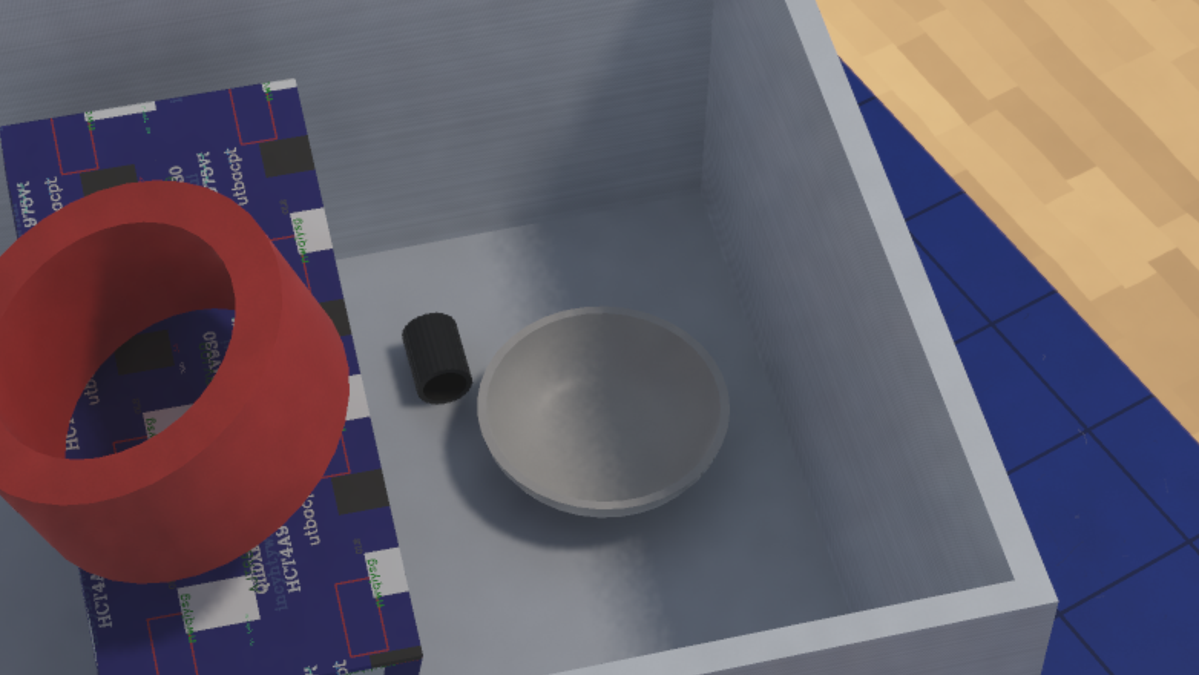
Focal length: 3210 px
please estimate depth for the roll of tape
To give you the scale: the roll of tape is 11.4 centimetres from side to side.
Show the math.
Real size ≈ 11.4 cm (as stated)
Edge pixels: (13, 243), (288, 518)
Apparent size = √((288 − 13)² + (518 − 243)²) = 389 px
Distance from the camera = focal length × real size ÷ apparent size = 3210 × 11.4 ÷ 389 = 94.1 cm
